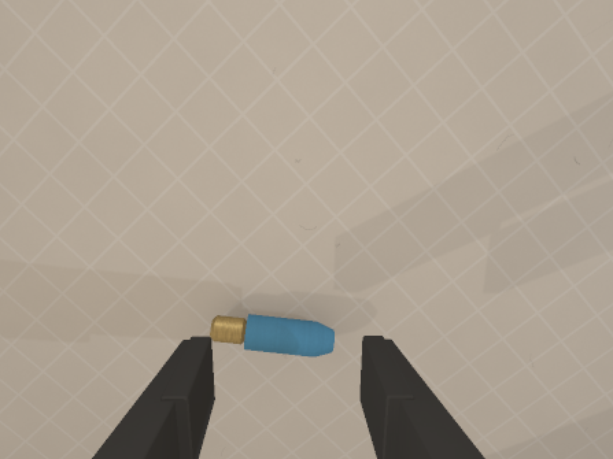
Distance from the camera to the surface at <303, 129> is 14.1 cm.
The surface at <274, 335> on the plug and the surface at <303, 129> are 7.9 cm apart.
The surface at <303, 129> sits 14.1 cm from the camera.
